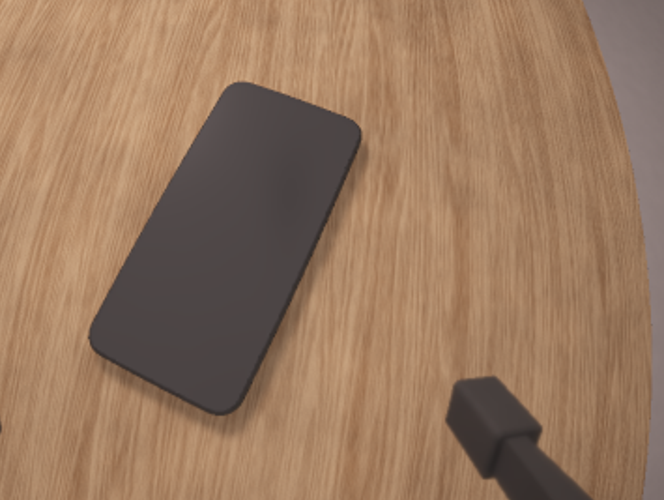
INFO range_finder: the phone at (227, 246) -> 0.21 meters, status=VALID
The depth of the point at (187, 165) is 0.221 meters.
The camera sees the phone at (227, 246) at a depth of 0.21 meters.
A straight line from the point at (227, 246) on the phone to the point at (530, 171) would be 0.167 meters long.
